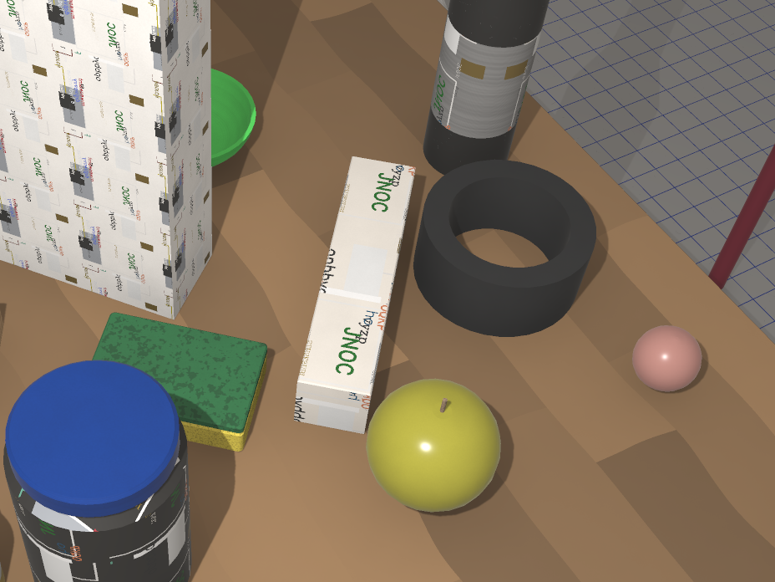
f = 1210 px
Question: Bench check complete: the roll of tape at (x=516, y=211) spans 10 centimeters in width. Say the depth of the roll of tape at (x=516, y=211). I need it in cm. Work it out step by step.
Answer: Physical span = 10.0 cm (as stated)
Edges: (420, 227), (585, 269)
Span in pixels = sqrt((585 - 420)^2 + (269 - 227)^2) = 170 px
Depth = focal length * physical span / span in pixels = 1210 * 10.0 / 170 = 71.2 cm
